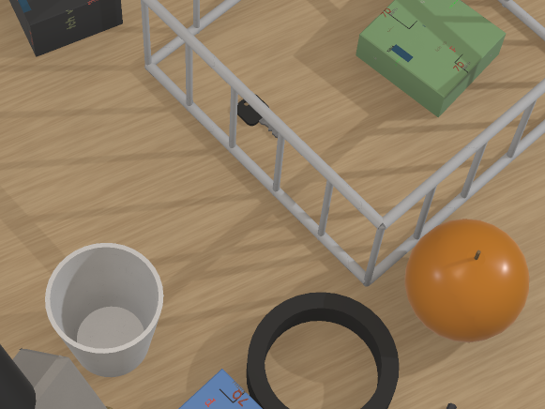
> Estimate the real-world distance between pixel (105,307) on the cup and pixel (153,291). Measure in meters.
0.07 meters
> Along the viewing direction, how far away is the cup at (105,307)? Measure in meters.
0.995 meters
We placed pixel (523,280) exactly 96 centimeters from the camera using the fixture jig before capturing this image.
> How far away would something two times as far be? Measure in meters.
1.92 meters
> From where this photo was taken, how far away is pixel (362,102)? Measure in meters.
1.078 meters
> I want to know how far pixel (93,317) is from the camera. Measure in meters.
0.995 meters
